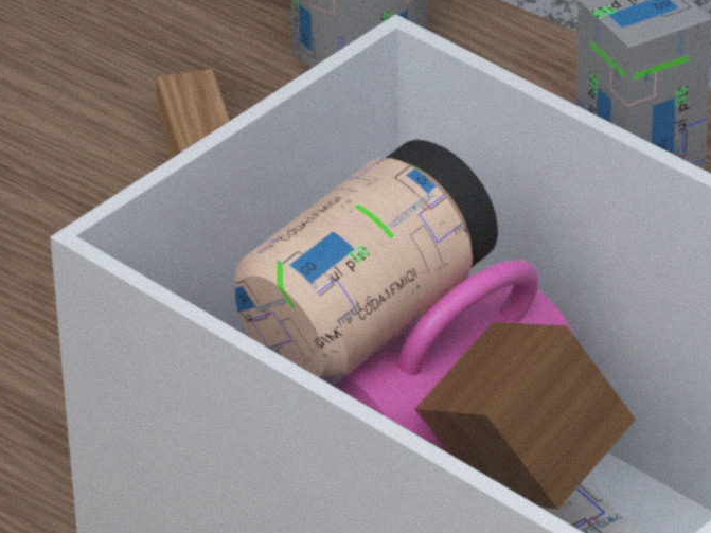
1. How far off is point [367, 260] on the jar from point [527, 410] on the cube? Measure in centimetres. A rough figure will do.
8 centimetres.
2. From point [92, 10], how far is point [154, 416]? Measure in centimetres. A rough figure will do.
45 centimetres.
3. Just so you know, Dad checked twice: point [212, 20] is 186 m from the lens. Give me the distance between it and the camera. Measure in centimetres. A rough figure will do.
Roughly 186 centimetres. The 186 m figure must have the wrong number or unit.
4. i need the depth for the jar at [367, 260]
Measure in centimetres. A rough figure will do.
144 centimetres.
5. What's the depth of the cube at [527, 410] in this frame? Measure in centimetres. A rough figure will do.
143 centimetres.
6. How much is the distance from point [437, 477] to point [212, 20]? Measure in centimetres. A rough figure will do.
56 centimetres.
